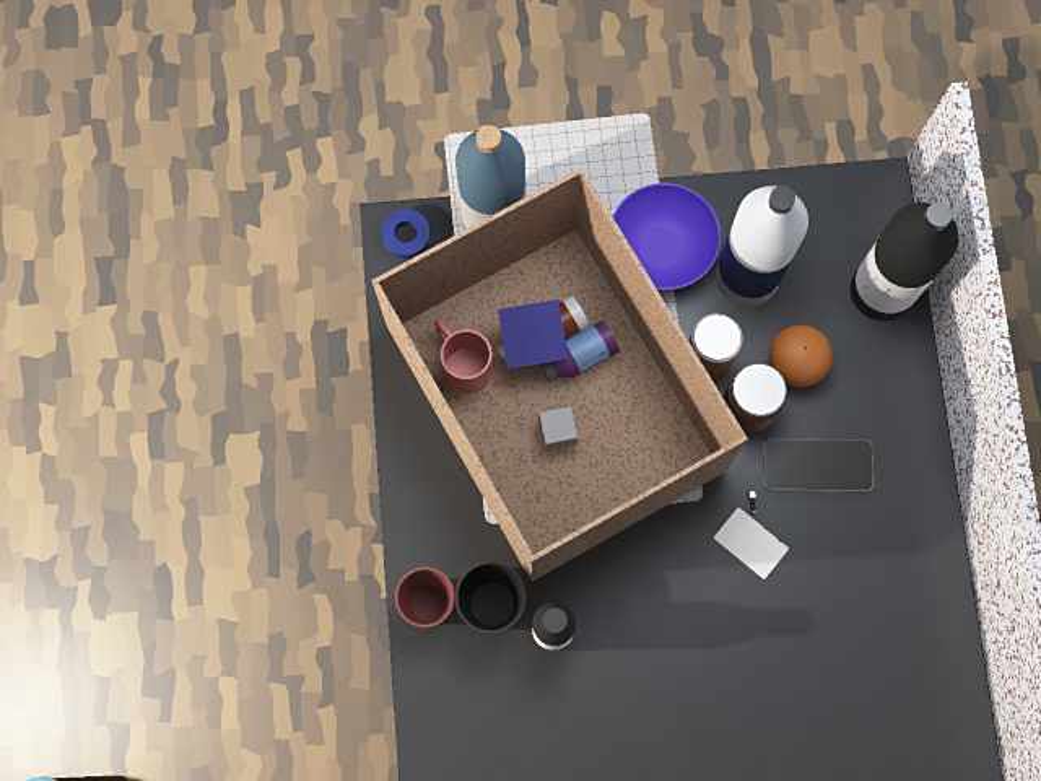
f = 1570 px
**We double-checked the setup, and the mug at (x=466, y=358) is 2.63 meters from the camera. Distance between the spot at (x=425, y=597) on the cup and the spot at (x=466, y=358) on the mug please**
around 0.4 meters

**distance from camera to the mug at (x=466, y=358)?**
2.63 meters

